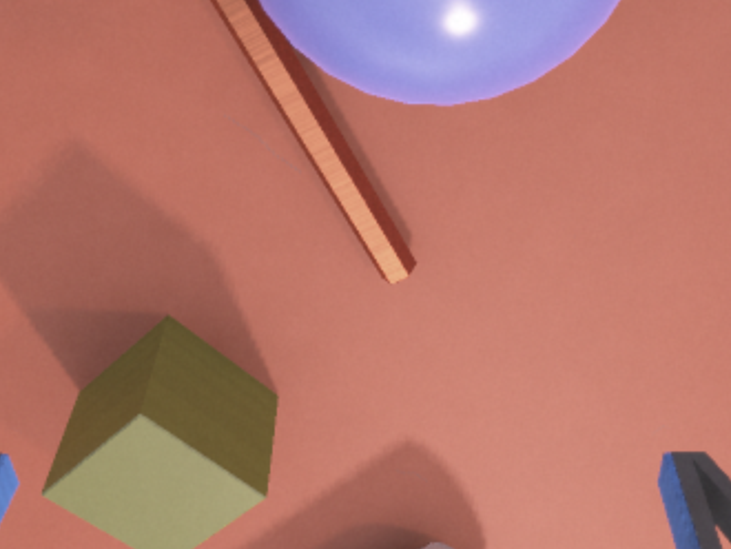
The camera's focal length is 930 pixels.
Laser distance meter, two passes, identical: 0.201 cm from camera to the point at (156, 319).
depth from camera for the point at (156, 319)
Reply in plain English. That 0.201 cm doesn't fit this picture. I'd estimate 0.201 meters.
